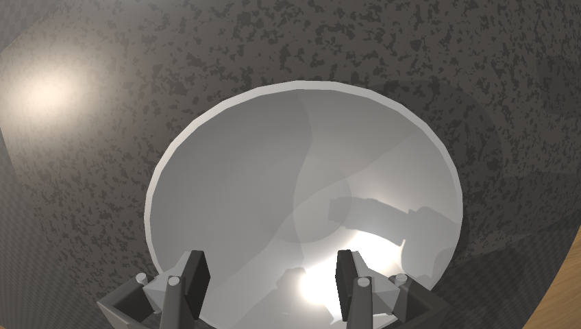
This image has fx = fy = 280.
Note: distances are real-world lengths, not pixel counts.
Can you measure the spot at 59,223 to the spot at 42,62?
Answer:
138 mm
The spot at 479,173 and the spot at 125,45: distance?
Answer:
251 mm
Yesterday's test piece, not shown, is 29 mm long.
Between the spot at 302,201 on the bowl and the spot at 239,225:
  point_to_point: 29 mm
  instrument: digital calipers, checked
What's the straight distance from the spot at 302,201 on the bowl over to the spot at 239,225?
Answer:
29 mm
